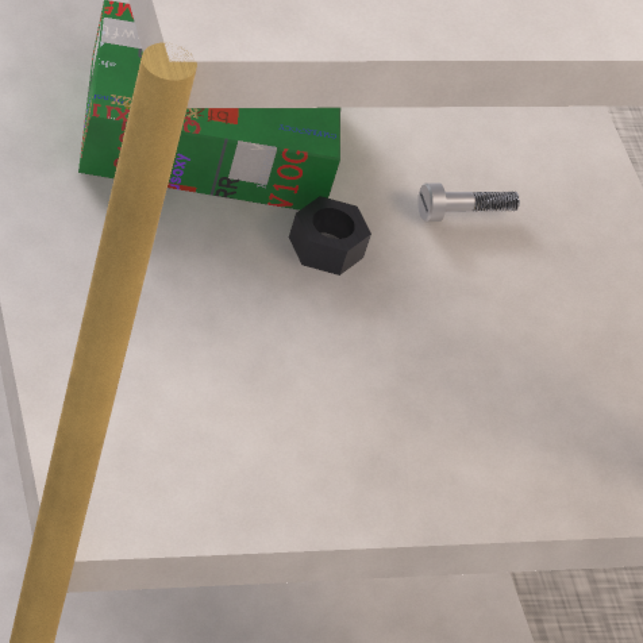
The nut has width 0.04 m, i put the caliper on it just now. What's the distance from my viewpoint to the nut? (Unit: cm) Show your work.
True size ≈ 4.0 cm, as given
Endpoints: (292, 225), (366, 245)
Size in the image = √((366 − 292)² + (245 − 225)²) = 77 px
Focal length ≈ 2490 px
Depth = focal length × true size ÷ size in the image = 2490 × 4.0 ÷ 77 = 129.4 cm
